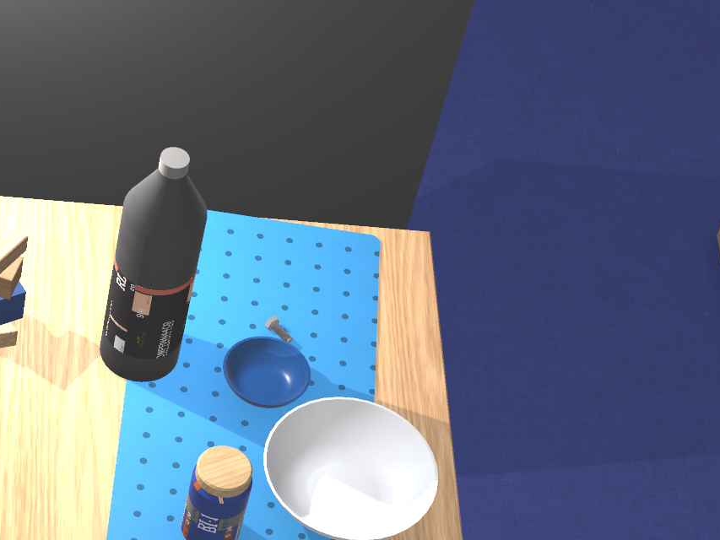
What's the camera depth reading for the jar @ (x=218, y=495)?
approx. 2.43 m
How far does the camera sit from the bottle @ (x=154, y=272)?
approx. 2.5 m
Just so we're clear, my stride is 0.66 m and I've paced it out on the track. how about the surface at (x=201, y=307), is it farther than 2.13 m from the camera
yes
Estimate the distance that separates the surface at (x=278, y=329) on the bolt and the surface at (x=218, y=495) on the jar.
approx. 0.33 m
